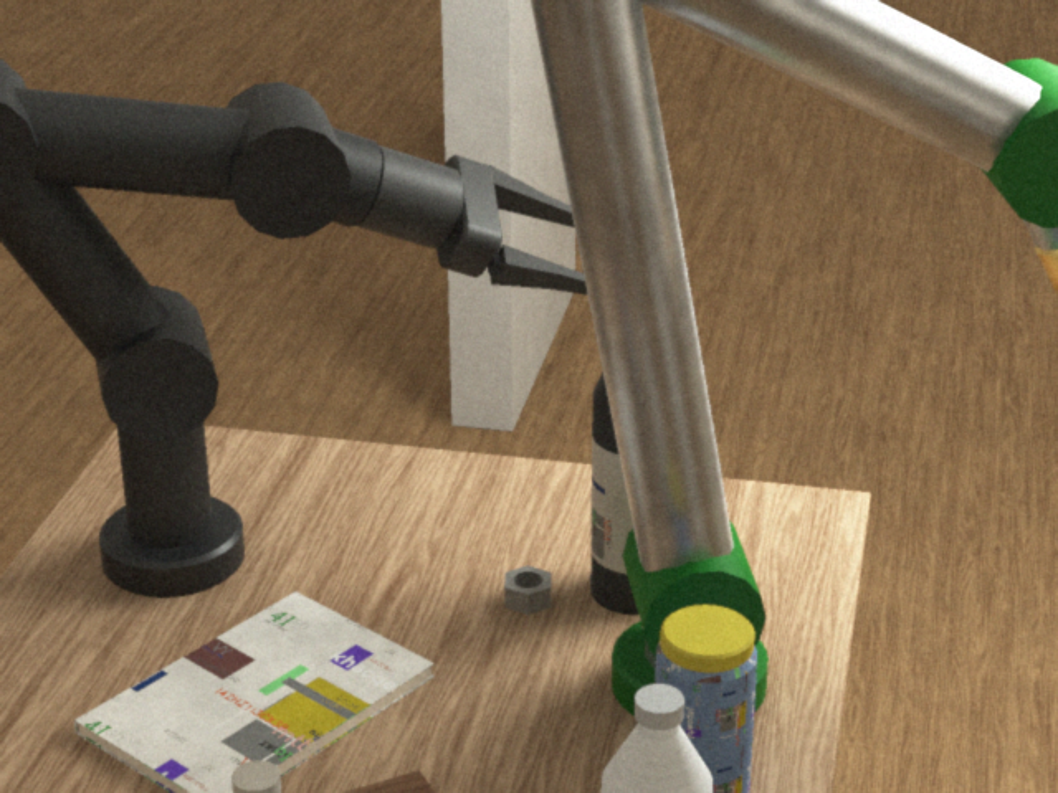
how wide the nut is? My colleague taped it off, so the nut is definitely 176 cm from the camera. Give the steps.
Depth = 176.0 cm (your figure)
Opposite edges: (505, 589), (551, 589)
Size in pixels = 551 − 505 = 46 px
Focal length ≈ 2150 px
Physical size = depth × size in pixels / focal length = 176.0 × 46 / 2150 = 3.8 cm
